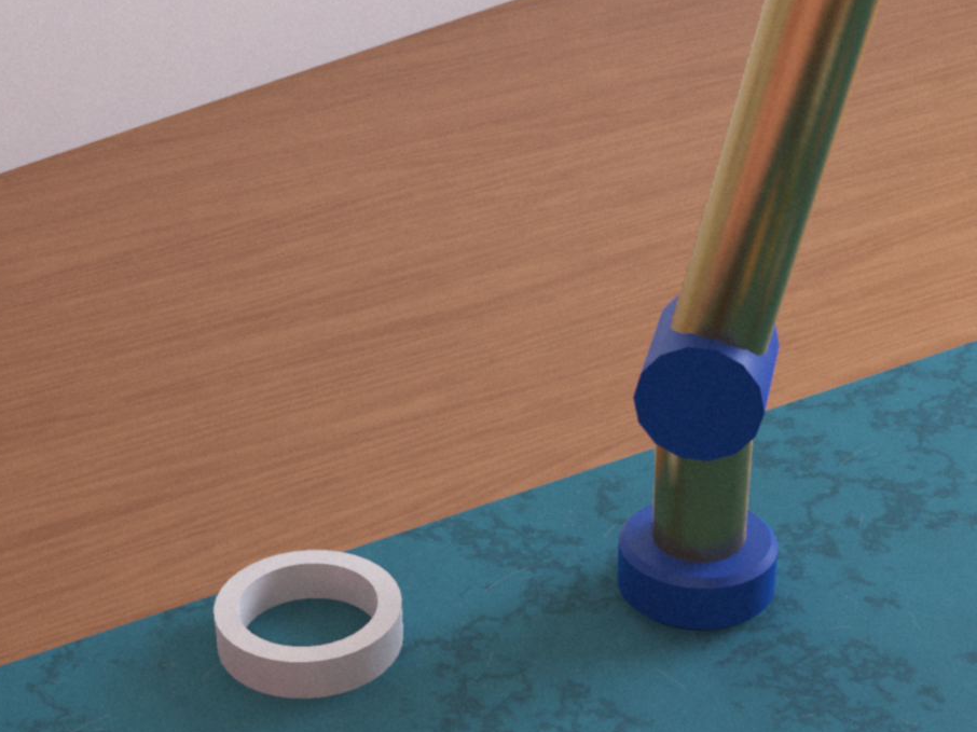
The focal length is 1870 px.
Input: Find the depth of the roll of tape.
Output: 0.966m
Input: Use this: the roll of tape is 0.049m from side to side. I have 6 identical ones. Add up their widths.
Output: 0.294m
